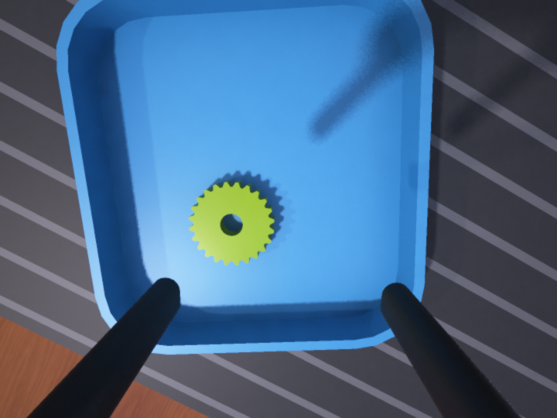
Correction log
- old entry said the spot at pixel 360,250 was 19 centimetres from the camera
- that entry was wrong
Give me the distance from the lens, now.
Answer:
23.4 centimetres
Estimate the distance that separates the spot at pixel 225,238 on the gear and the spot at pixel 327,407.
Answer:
17.4 centimetres
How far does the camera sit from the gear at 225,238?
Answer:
22.1 centimetres
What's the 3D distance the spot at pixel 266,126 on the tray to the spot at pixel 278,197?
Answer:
5.2 centimetres
